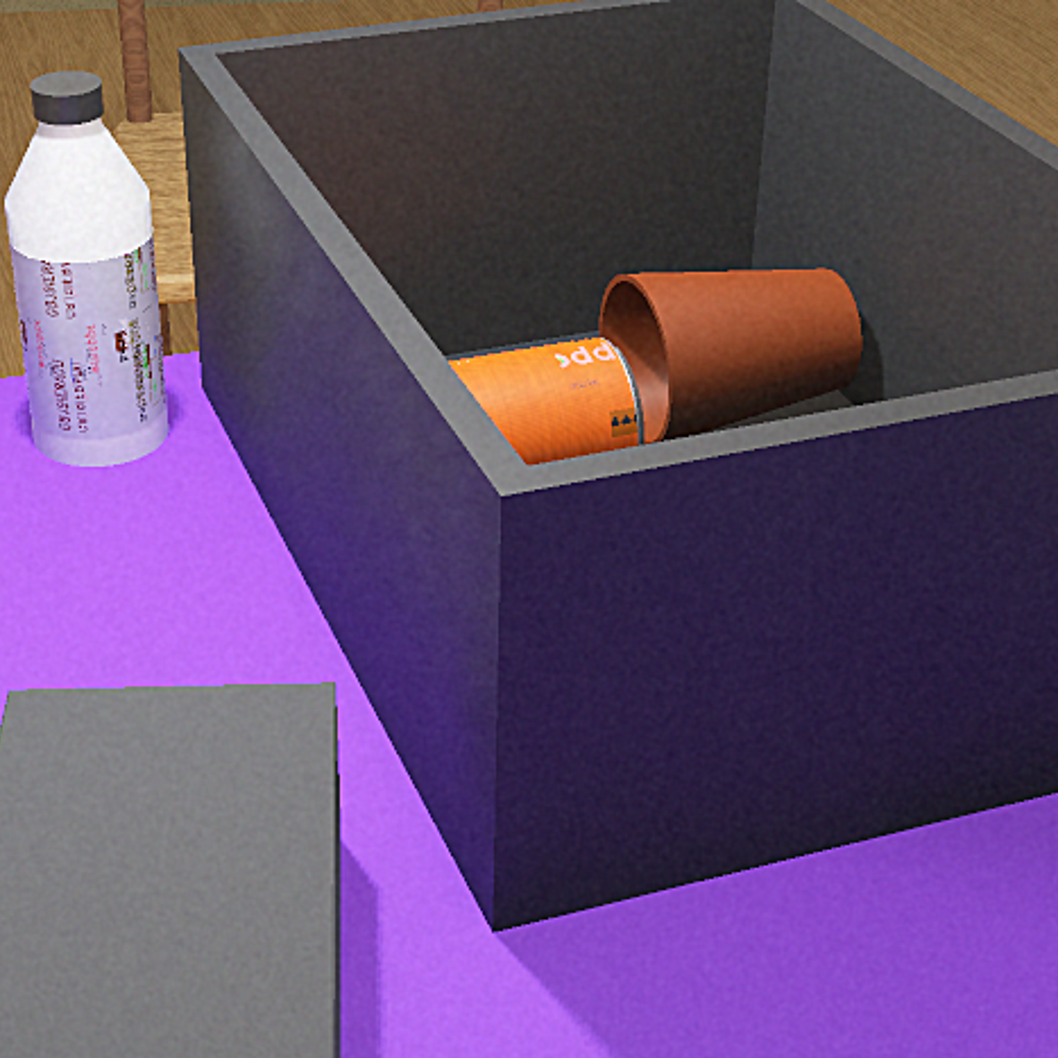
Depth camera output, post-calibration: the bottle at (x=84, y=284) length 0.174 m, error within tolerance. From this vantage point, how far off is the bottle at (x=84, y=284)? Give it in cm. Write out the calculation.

Actual size = 17.4 cm, as given
Edge pixels: (62, 71), (106, 465)
Size in pixels = √((106 - 62)² + (465 - 71)²) = 396 px
Focal length ≈ 2070 px
Distance from the camera = focal length × actual size / size in pixels = 2070 × 17.4 / 396 = 91.0 cm
